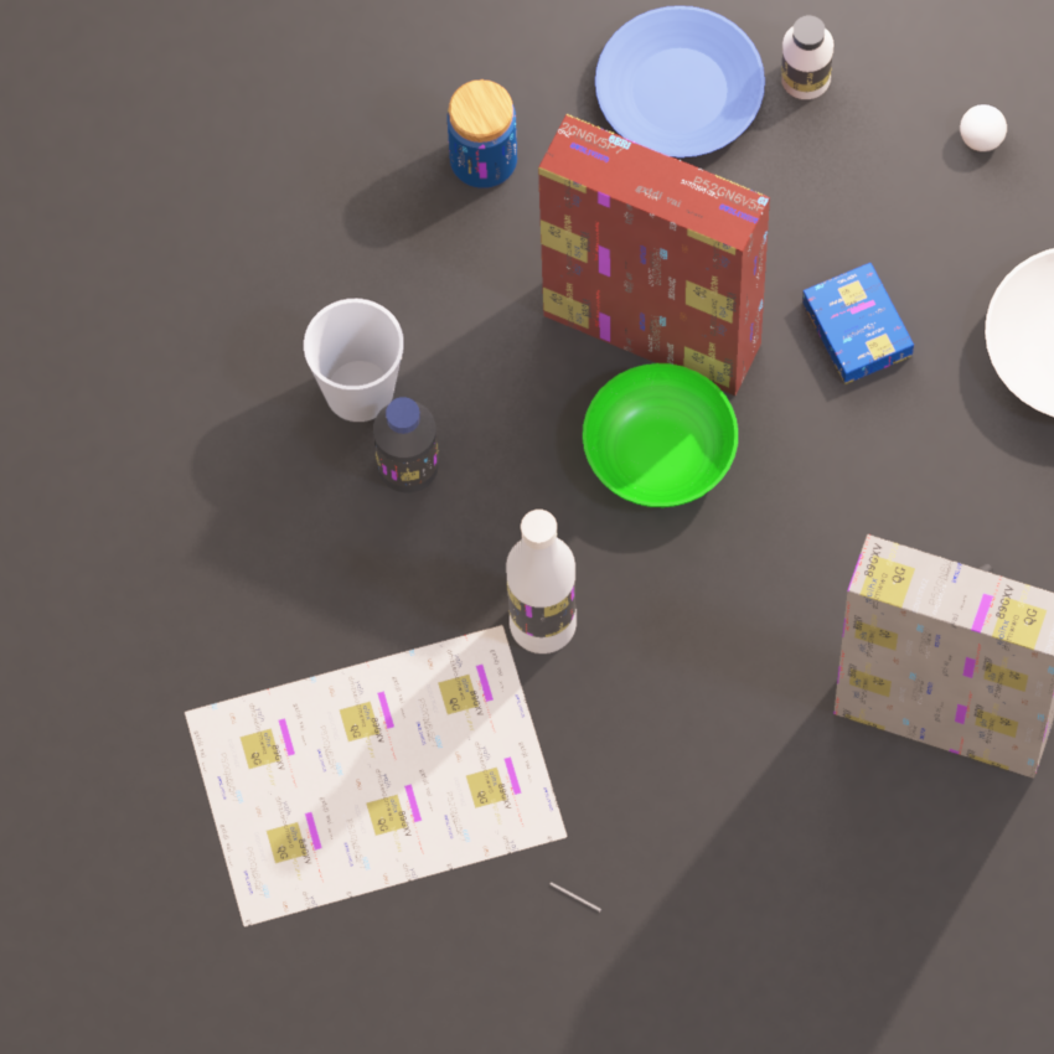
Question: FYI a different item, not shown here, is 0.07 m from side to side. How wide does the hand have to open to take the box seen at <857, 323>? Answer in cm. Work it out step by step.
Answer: Depth ≈ 462.9 cm
Endpoints: (822, 341), (892, 305)
Apparent span = √((892 - 822)² + (341 - 305)²) = 79 px
Focal length ≈ 5030 px
True span = depth · apparent span / focal length = 462.9 · 79 / 5030 = 7.3 cm
